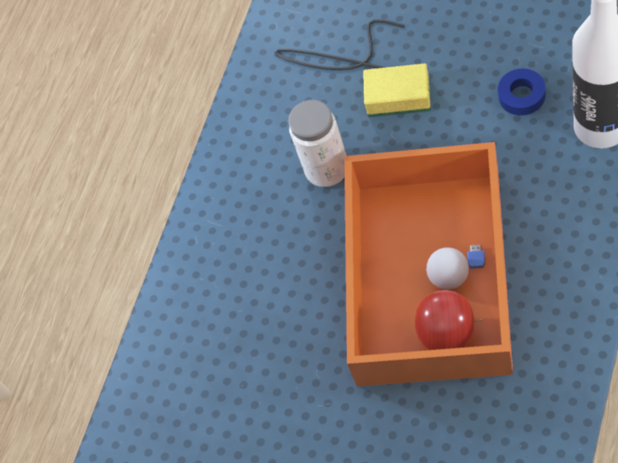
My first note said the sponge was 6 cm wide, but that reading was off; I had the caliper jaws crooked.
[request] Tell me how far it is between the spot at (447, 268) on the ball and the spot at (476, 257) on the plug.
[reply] Approximately 6 cm
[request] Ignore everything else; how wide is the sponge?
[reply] Approximately 9 cm
